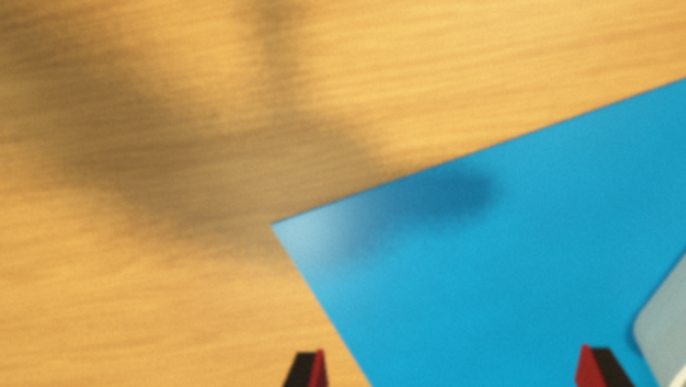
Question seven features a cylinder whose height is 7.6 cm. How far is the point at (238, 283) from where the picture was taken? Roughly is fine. around 28 cm
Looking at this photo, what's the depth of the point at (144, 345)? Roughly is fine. around 31 cm
